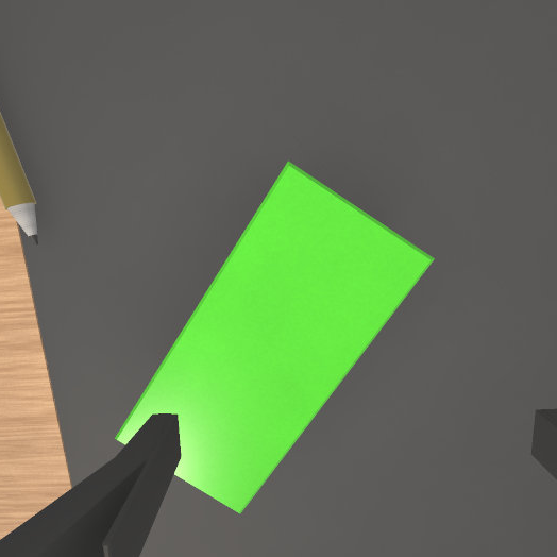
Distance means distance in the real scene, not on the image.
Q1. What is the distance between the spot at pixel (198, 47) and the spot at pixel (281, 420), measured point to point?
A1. 11.6 centimetres

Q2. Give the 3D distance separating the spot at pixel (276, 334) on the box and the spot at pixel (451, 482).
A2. 10.7 centimetres

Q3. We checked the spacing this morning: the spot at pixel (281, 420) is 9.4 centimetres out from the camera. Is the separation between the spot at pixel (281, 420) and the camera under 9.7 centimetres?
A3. yes

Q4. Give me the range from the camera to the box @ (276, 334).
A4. 8.9 centimetres

